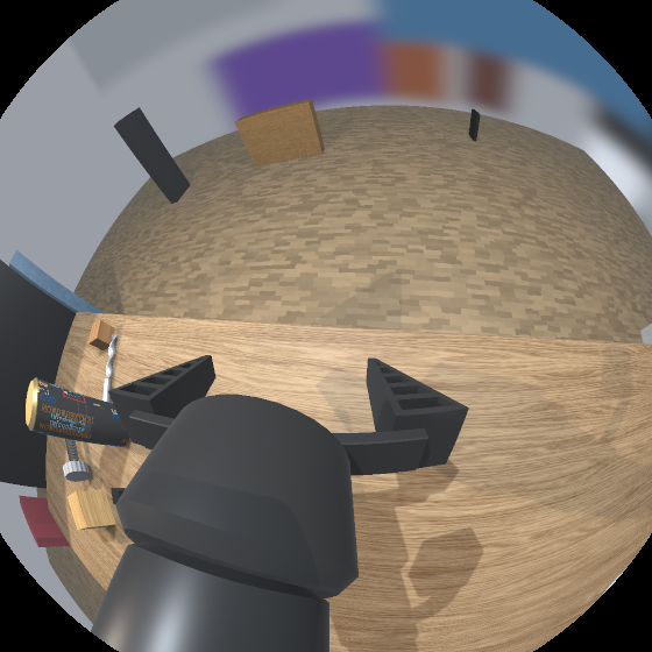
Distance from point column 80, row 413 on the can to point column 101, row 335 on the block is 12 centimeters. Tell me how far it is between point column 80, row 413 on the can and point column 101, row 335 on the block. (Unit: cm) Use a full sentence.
As the crow flies, point column 80, row 413 on the can to point column 101, row 335 on the block is 12 centimeters.
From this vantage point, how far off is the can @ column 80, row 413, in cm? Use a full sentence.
The camera sees the can @ column 80, row 413 at a depth of 10.1 centimeters.
